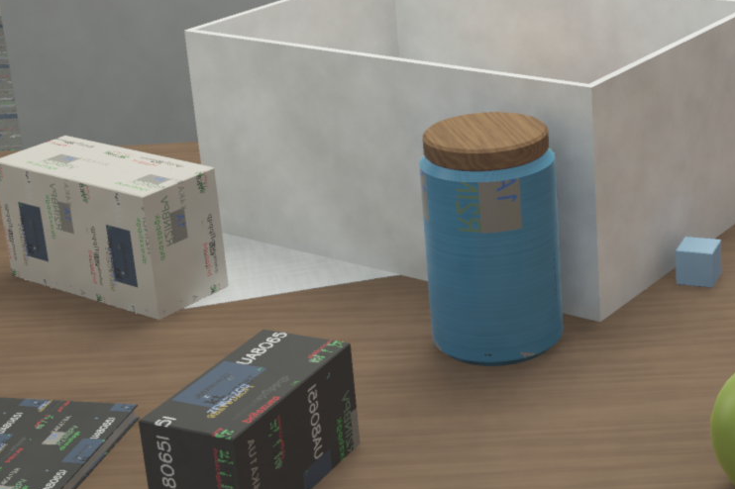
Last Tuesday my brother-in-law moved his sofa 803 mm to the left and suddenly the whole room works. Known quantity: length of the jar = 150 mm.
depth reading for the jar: 870 mm.
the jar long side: 150 mm.
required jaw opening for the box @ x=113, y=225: 104 mm.
